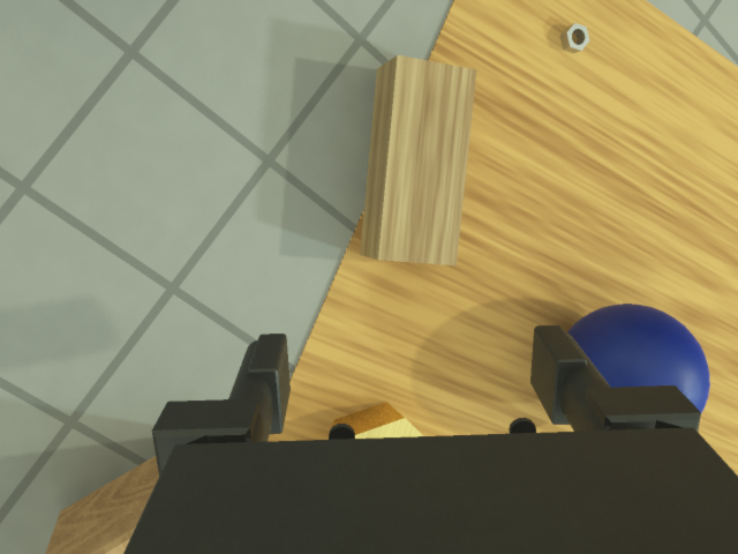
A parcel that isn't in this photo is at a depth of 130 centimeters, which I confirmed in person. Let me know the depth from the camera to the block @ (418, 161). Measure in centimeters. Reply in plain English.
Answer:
The block @ (418, 161) sits 21.8 centimeters from the camera.
